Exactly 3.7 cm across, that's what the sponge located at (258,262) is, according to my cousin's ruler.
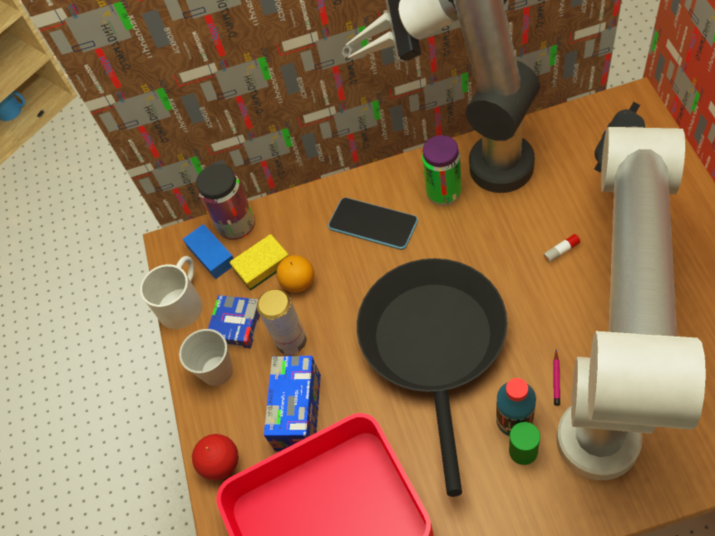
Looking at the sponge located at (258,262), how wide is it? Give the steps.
True span = 3.7 cm, as given
There's nothing to calculate: the width is 3.7 cm.
